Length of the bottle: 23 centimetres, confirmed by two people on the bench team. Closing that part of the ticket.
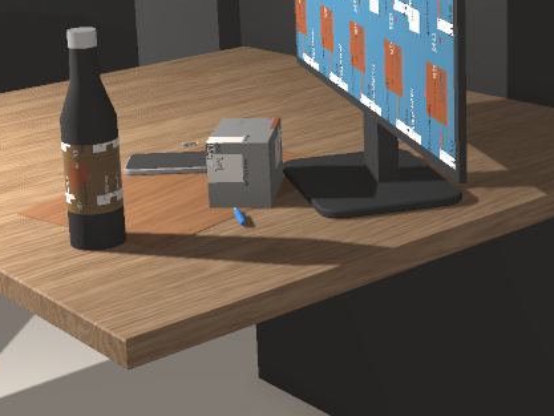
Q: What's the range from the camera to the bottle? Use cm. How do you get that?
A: Real span ≈ 23.0 cm (your figure)
Edges: (80, 28), (99, 248)
Apparent span = √((99 - 80)² + (248 - 28)²) = 221 px
Focal length ≈ 1270 px
Depth = focal length × real span / apparent span = 1270 × 23.0 / 221 = 132.2 cm
